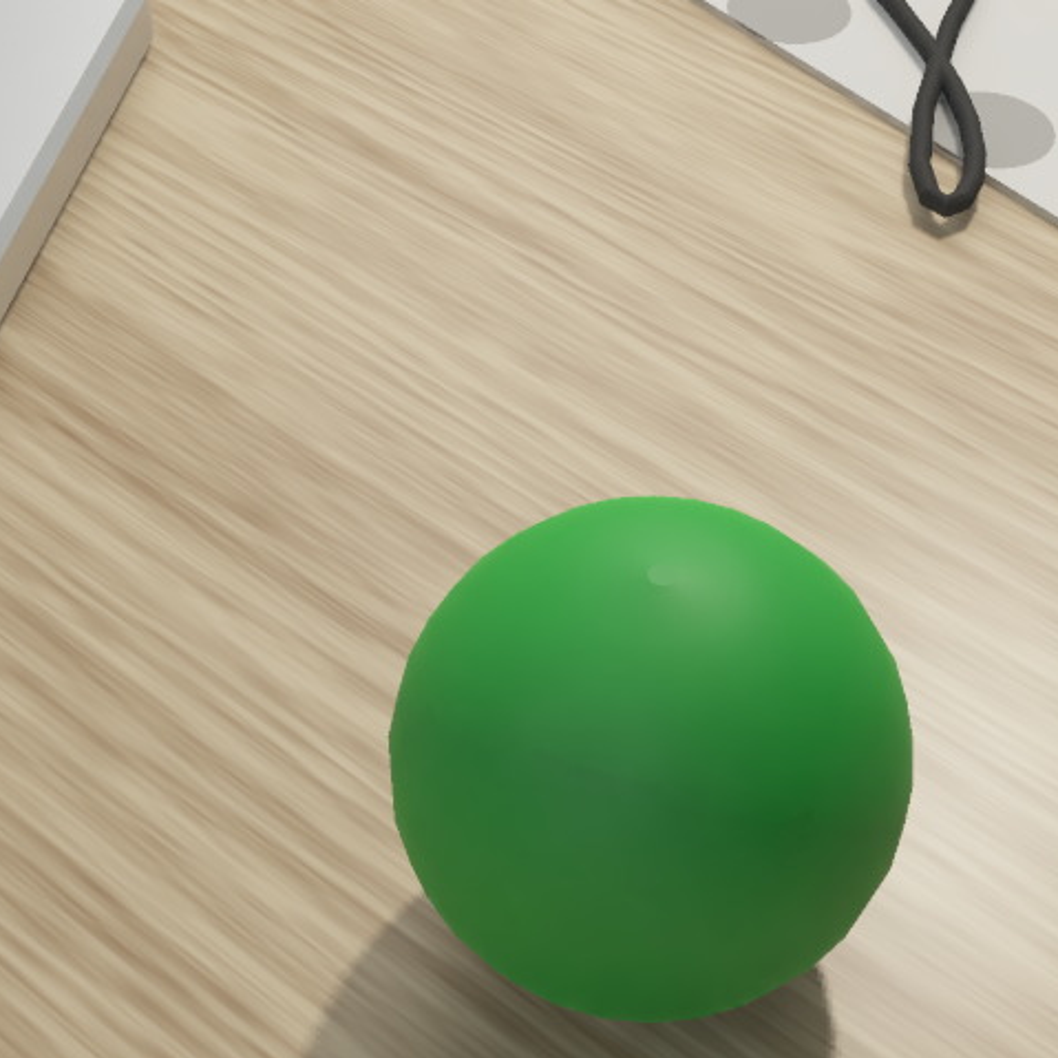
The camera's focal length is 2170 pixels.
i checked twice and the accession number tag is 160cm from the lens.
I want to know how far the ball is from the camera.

The ball has a depth from the camera of 20.8cm.

